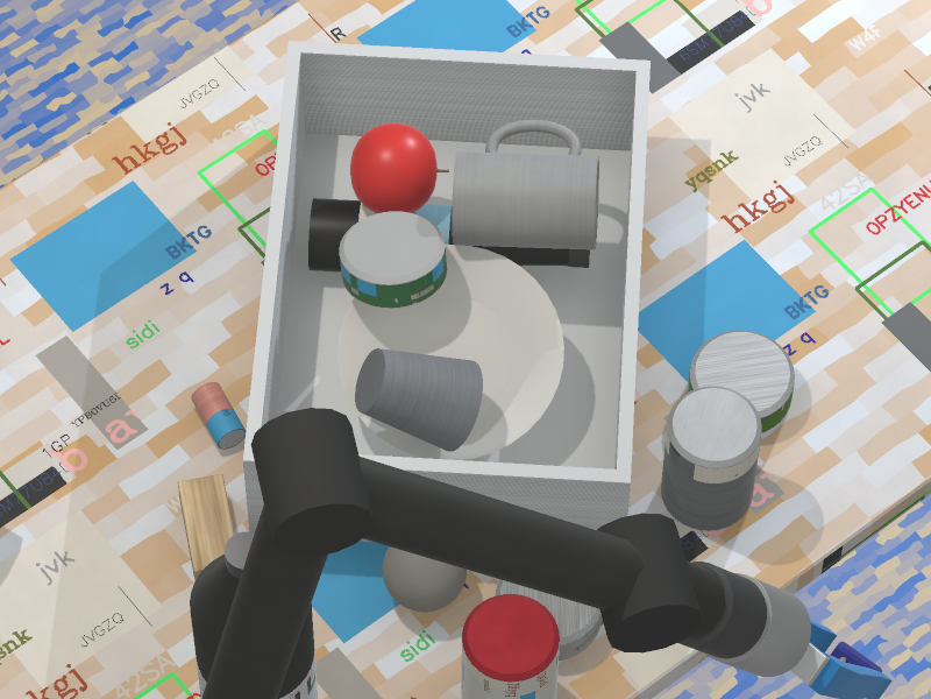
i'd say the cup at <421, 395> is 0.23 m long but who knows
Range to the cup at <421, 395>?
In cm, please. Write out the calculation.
Physical size ~ 10.0 cm
Opposite edges: (359, 372), (477, 411)
Size in the image = sqrt((477 - 359)**2 + (411 - 372)**2) = 124 px
Focal length ~ 3800 px
Distance = focal length * physical size / size in the image = 3800 * 10.0 / 124 = 306.5 cm
